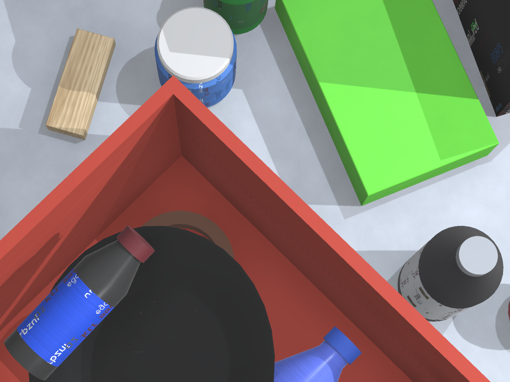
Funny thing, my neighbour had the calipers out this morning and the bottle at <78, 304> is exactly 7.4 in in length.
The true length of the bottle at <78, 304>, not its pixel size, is 7.4 in.
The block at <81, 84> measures 2.2 in across.
